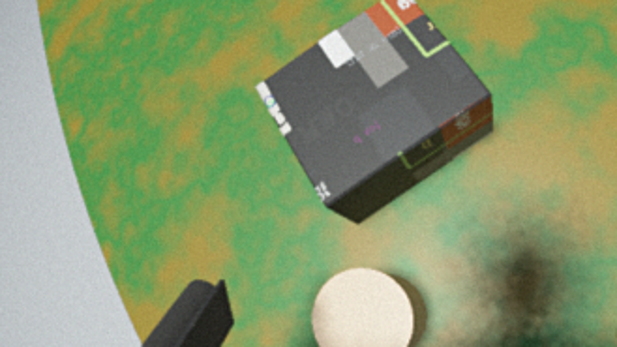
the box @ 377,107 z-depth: 14.6cm.
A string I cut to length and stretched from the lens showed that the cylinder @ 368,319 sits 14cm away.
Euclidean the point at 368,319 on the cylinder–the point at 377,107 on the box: 6.6cm.
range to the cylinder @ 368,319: 14cm.
